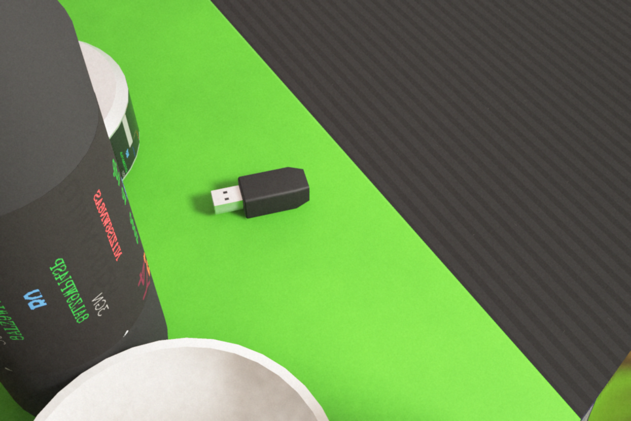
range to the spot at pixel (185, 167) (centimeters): 33.2
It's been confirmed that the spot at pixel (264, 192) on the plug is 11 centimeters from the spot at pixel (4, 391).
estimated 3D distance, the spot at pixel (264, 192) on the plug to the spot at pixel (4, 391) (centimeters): 11
